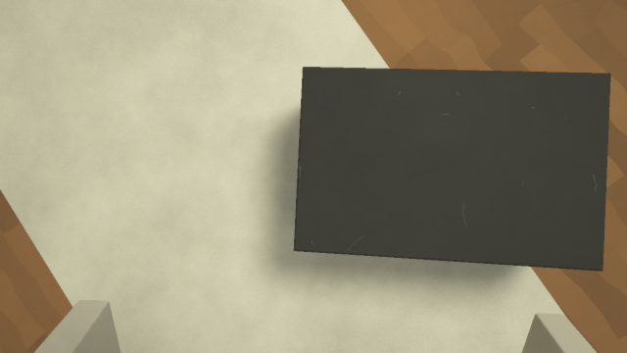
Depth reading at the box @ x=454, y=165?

approx. 15 centimeters

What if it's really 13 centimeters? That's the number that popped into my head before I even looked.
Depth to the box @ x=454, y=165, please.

approx. 15 centimeters

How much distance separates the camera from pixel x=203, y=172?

approx. 21 centimeters

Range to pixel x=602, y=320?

approx. 19 centimeters

